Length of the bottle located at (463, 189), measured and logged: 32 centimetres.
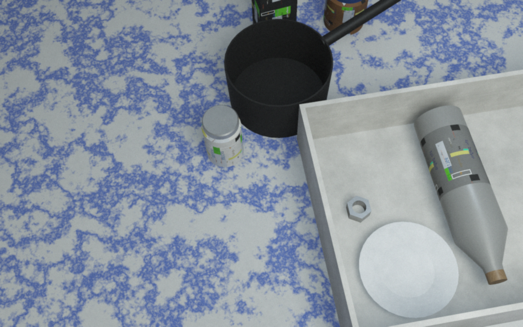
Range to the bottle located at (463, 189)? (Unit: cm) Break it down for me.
Physical size ≈ 32.0 cm (as stated)
Opposite edges: (431, 109), (500, 282)
Size in pixels = √((500 − 431)² + (282 − 109)²) = 186 px
Focal length ≈ 550 px
Distance = focal length × physical size ÷ size in pixels = 550 × 32.0 ÷ 186 = 94.6 cm
